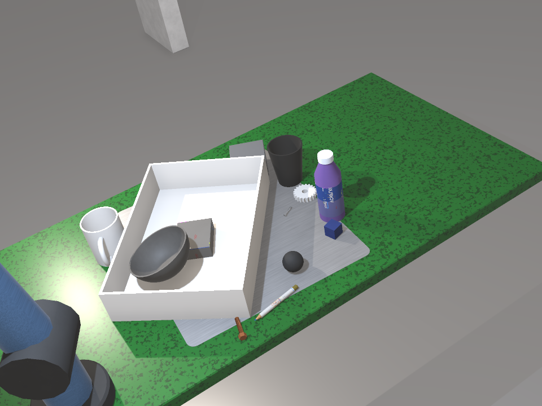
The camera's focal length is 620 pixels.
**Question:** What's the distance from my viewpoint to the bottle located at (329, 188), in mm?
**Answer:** 1184 mm

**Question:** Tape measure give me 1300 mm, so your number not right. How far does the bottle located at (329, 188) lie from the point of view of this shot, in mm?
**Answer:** 1300 mm

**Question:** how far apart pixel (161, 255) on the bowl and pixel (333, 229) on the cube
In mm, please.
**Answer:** 373 mm

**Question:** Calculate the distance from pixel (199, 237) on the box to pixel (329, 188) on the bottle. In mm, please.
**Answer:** 302 mm

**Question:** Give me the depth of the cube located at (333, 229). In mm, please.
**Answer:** 1309 mm

